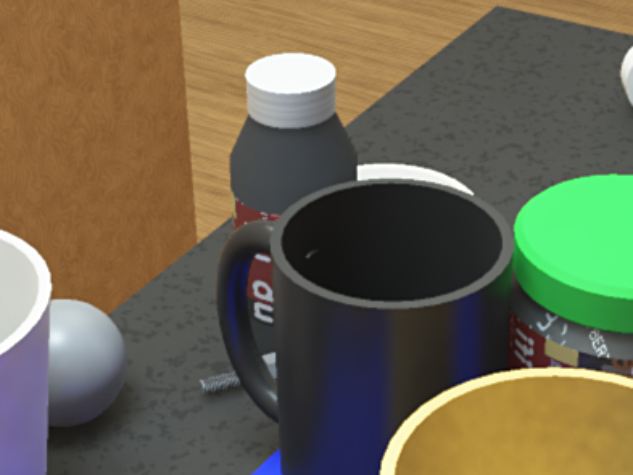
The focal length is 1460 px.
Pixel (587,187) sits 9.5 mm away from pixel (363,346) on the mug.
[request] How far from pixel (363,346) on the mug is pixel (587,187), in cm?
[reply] That 9.5 mm doesn't fit this picture. I'd estimate 9.5 centimeters.
